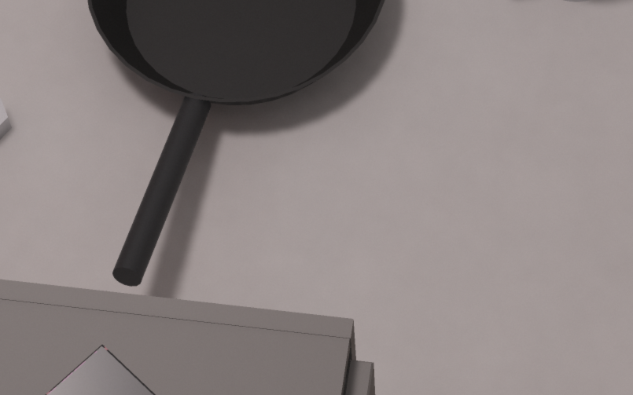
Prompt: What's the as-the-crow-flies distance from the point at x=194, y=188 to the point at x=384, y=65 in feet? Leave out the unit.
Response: 0.6

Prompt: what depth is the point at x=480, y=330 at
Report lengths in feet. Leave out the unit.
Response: 4.9

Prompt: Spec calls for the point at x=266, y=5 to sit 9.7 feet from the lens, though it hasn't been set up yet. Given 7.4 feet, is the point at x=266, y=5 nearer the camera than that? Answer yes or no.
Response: yes

